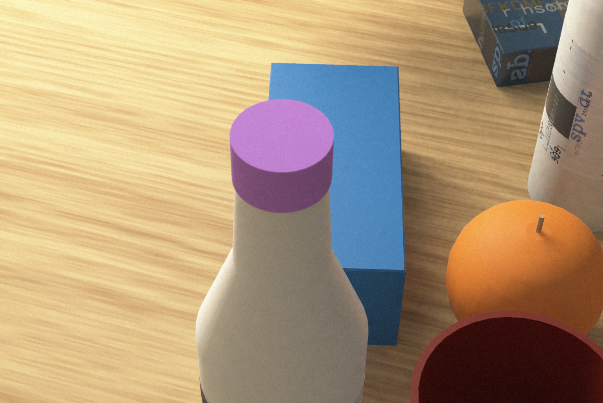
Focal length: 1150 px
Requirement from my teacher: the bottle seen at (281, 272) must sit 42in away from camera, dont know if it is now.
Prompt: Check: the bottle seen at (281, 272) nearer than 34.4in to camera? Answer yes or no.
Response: yes

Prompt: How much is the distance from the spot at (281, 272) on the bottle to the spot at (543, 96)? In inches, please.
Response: 14.7in

